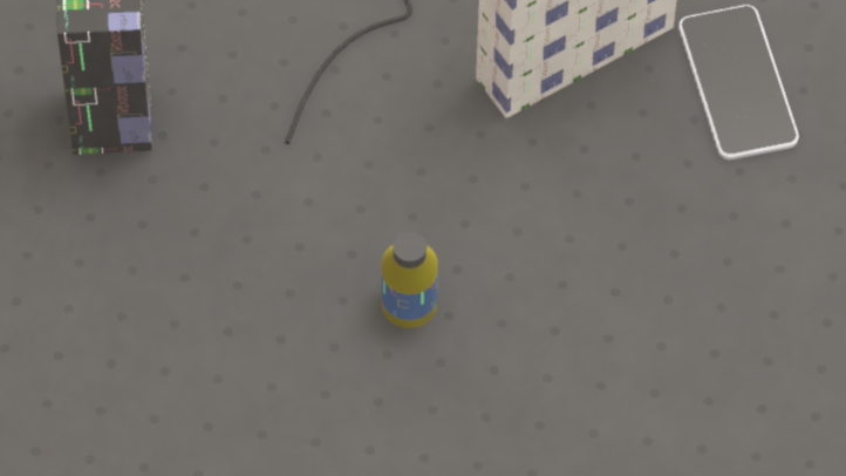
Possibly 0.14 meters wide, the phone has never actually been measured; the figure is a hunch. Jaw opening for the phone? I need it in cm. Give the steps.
Distance: about 364.5 cm
Opposite edges: (699, 95), (776, 69)
Size in the image = sqrt((776 - 699)^2 + (95 - 69)^2) = 81 px
Focal length: about 3890 px
True size = distance * size in the image / focal length = 364.5 * 81 / 3890 = 7.6 cm
